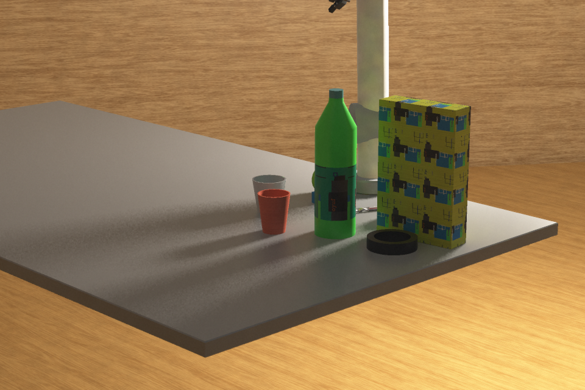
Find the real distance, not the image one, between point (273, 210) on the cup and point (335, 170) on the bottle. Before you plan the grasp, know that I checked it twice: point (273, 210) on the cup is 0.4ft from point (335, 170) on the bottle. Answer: 0.4ft, as you mentioned.
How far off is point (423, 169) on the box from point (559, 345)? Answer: 4.2ft
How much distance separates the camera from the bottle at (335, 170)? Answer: 6.7ft from the camera.
